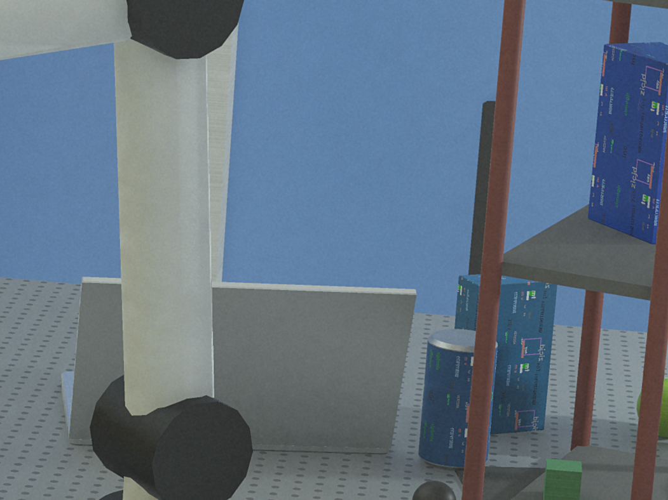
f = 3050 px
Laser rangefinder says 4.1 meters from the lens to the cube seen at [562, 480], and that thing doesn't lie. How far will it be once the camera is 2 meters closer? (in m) 2.1 meters
